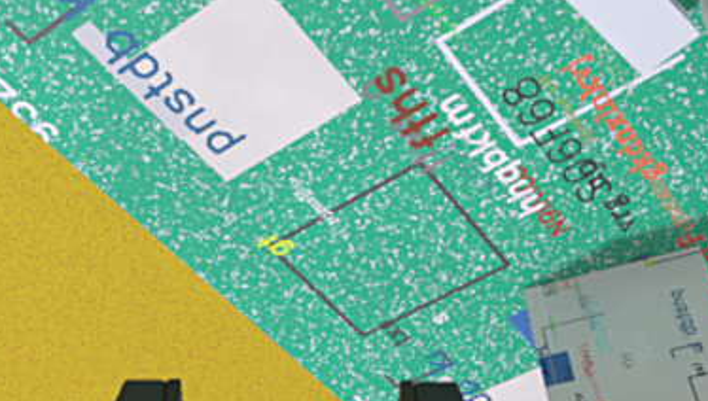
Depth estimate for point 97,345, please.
The camera is separated from point 97,345 by 155 cm.

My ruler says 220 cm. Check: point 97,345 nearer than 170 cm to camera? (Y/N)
N

